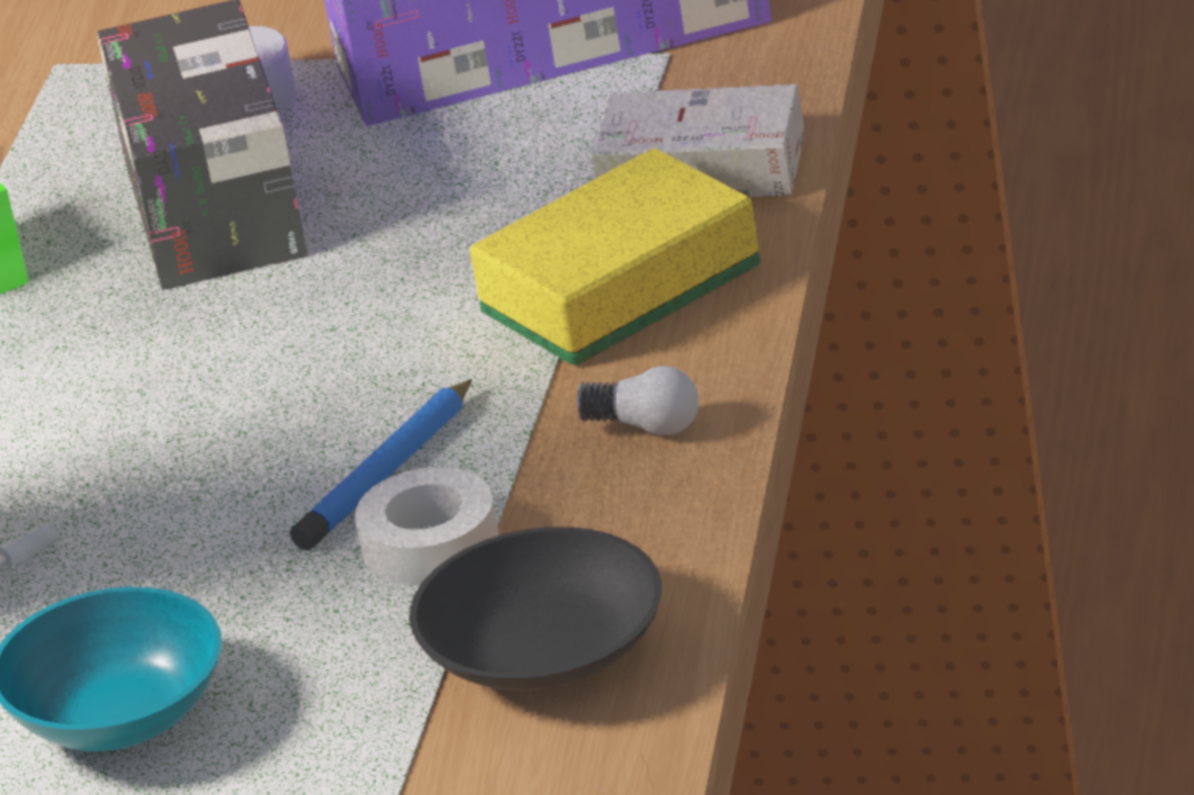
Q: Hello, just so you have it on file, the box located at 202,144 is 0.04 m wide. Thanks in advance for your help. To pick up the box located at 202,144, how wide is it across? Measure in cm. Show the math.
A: Physical size ~ 4.0 cm, as given
There's nothing to calculate: the width is 4.0 cm.
